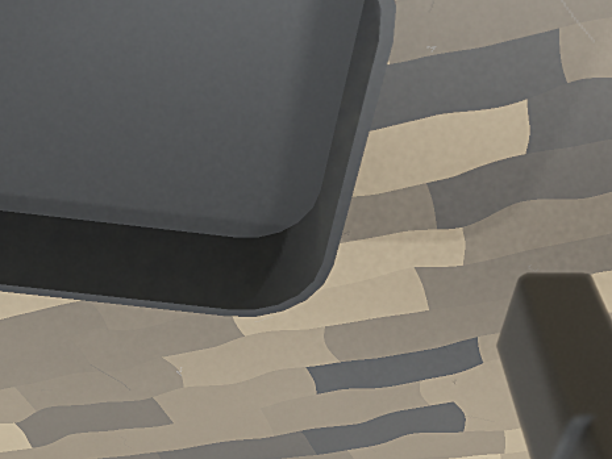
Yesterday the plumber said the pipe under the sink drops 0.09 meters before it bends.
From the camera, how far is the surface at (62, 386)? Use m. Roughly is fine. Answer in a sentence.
The camera is separated from the surface at (62, 386) by 0.37 meters.
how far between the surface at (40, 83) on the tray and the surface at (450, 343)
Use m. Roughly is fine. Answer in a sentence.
The segment joining the surface at (40, 83) on the tray and the surface at (450, 343) has a length of 0.2 meters.
